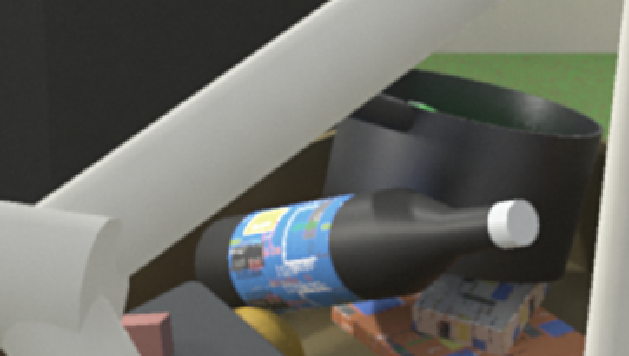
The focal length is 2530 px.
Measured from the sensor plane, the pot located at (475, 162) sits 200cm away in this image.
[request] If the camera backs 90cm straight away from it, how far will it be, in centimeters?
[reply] 290cm
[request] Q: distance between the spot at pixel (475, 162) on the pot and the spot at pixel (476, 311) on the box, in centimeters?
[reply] Roughly 14.7cm
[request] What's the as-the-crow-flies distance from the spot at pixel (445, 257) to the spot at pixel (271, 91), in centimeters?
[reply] Roughly 69.5cm
